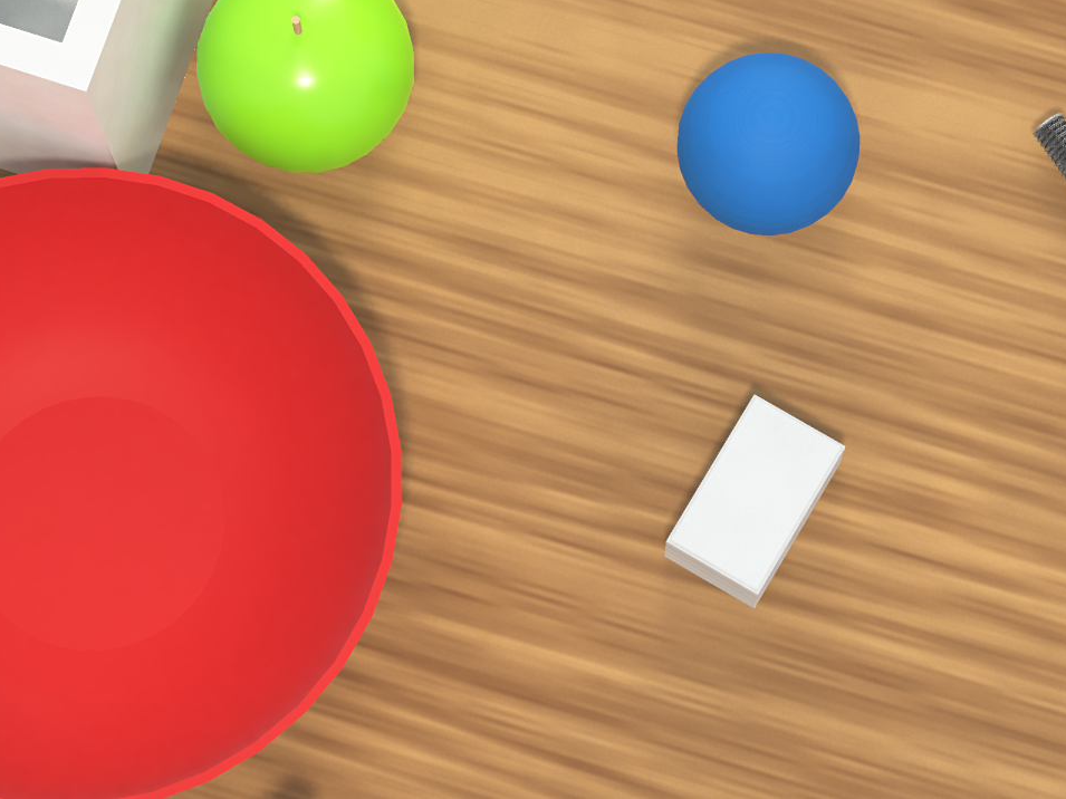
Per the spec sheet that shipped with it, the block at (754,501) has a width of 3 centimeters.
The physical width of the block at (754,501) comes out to 3 centimeters.
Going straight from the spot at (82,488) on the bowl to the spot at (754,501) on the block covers 19 centimeters.
